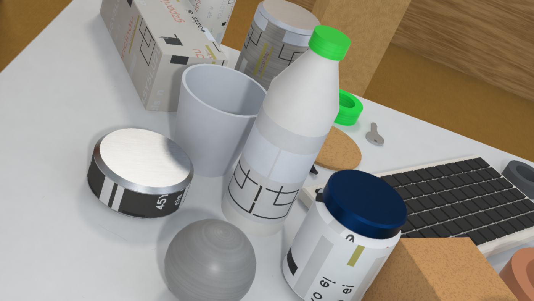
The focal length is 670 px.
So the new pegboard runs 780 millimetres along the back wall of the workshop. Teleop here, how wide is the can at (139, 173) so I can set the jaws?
The width of the can at (139, 173) is 82 millimetres.
